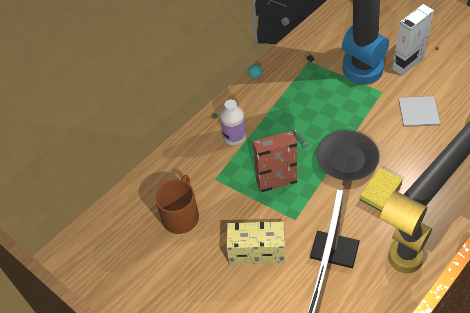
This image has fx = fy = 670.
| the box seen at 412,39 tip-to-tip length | 0.6 ft |
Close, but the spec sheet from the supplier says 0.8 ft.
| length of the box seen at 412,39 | 0.8 ft |
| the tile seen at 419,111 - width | 0.4 ft |
